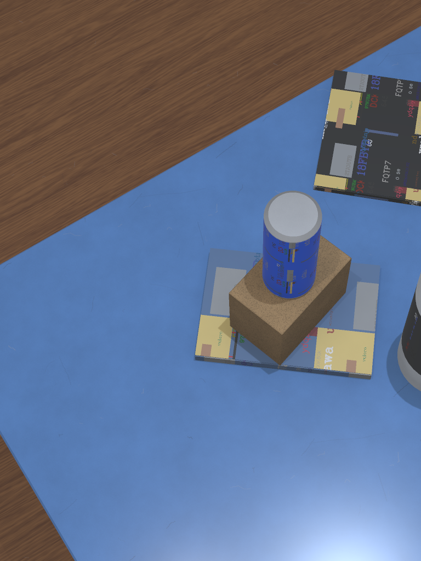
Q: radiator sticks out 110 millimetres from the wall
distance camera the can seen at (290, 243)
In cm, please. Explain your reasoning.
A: Physical size ≈ 5.1 cm
Edges: (263, 243), (318, 245)
Size in pixels = √((318 − 263)² + (245 − 243)²) = 55 px
Focal length ≈ 1220 px
Distance = focal length × physical size / size in pixels = 1220 × 5.1 / 55 = 113.1 cm
